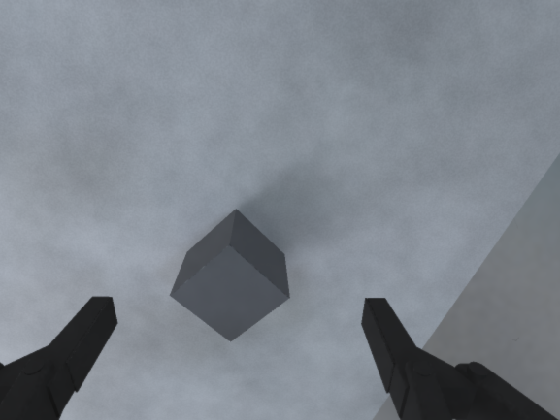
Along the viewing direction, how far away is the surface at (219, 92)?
Approximately 13.6 cm.
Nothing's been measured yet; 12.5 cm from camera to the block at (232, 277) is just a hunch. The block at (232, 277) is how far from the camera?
Approximately 13.2 cm.
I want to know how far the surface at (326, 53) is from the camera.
Approximately 13.3 cm.
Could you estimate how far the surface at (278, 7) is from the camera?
Approximately 12.5 cm.
